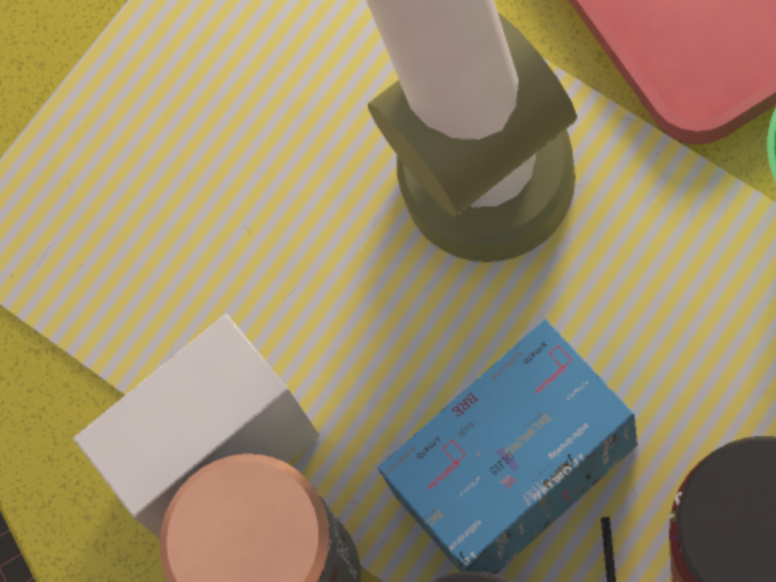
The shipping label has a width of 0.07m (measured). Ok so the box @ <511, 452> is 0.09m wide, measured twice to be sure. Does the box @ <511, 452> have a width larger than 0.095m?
no

